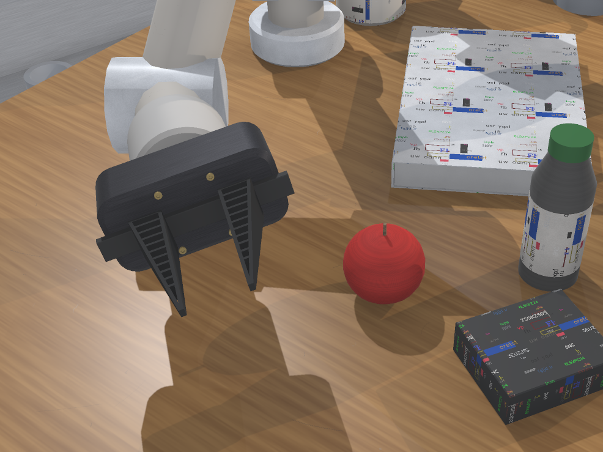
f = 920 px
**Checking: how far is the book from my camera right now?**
about 847mm

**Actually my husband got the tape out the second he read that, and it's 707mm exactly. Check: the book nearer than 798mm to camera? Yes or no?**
yes

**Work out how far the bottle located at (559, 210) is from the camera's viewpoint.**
about 544mm

